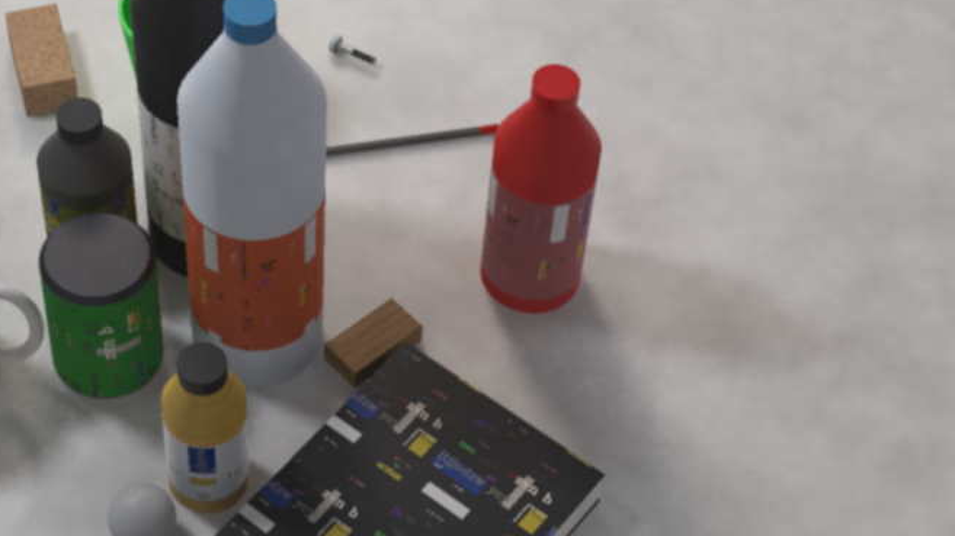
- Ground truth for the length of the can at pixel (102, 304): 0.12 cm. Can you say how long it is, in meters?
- About 0.12 m, going by the photo. Is 0.12 cm a typo?
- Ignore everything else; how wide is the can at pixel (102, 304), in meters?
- about 0.07 m
